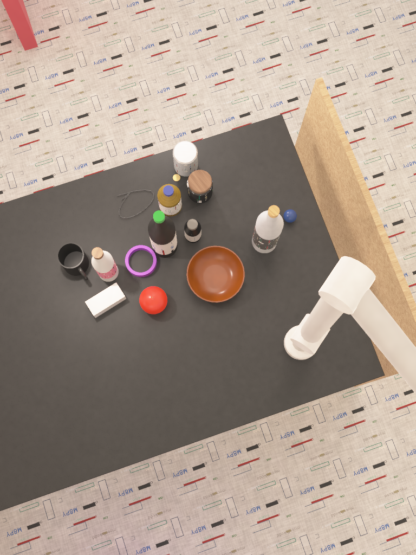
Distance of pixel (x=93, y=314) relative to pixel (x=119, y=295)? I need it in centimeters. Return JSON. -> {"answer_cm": 9}
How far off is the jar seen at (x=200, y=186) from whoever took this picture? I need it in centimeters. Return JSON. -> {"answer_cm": 209}
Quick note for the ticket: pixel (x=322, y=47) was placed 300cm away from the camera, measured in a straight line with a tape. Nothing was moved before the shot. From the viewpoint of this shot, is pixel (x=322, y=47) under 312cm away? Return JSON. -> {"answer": true}
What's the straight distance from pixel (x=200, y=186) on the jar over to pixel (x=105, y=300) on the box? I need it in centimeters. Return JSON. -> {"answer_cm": 40}
